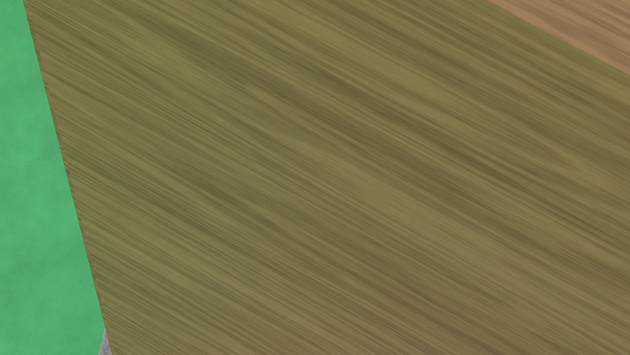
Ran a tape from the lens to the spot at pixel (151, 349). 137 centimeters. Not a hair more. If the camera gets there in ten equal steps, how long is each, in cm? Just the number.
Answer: 13.7
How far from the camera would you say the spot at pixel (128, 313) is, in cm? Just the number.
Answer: 133.3
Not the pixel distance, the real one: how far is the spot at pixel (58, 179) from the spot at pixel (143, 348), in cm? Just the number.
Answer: 127.4
